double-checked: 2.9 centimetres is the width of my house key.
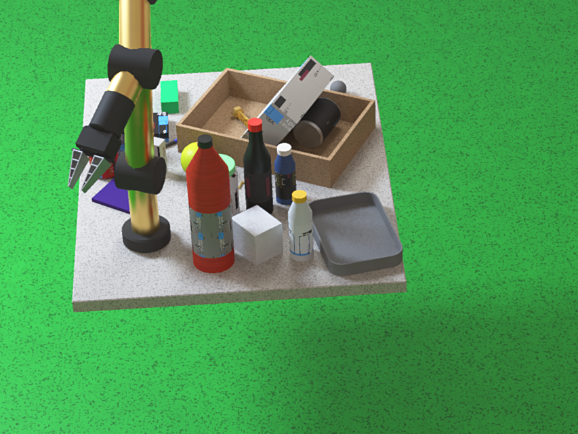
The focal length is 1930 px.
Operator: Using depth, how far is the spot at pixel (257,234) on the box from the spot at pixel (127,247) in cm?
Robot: About 30 centimetres
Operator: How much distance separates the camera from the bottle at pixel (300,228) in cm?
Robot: About 402 centimetres
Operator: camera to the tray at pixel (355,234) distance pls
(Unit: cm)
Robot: About 413 centimetres
